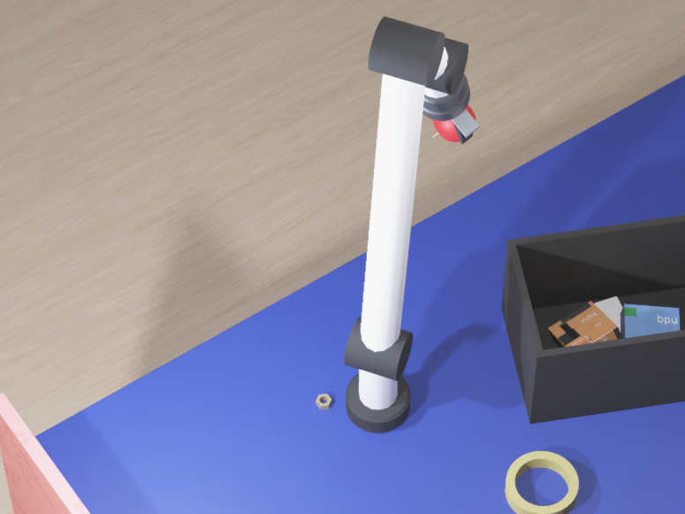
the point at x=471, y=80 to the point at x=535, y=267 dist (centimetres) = 126
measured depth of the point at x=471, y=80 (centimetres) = 490
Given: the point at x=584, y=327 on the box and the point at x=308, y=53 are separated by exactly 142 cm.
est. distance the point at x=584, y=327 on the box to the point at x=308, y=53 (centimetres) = 142
